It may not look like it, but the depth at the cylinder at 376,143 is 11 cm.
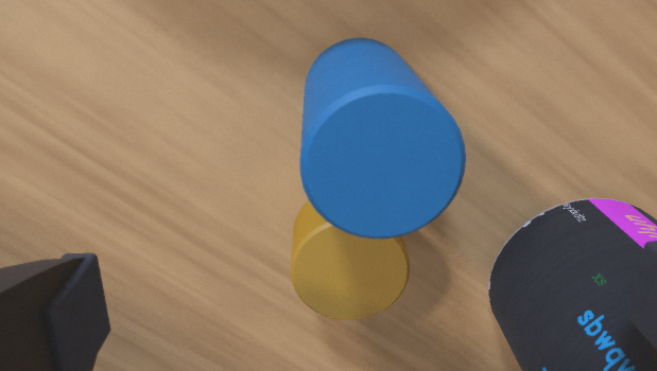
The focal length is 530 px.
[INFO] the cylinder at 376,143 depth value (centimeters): 11
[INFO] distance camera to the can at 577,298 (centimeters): 15.2
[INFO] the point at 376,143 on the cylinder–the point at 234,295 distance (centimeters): 11.8
